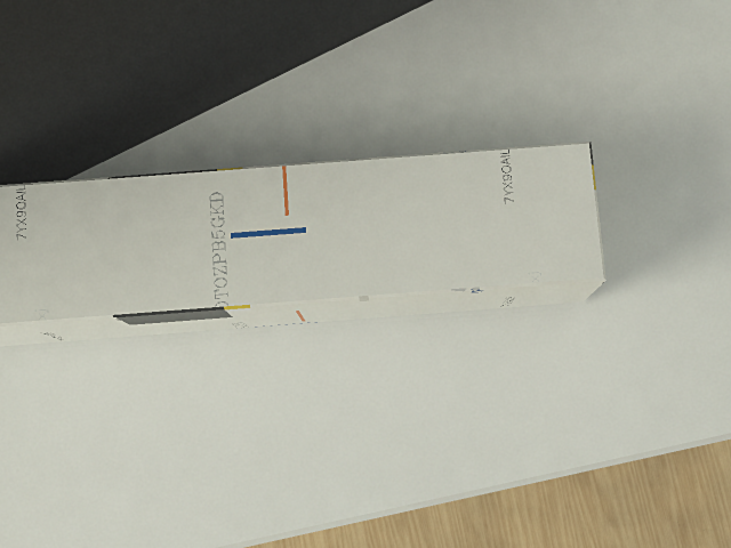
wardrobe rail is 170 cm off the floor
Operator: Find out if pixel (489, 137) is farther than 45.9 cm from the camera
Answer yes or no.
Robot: No
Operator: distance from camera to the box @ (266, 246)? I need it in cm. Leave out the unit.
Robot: 33.4
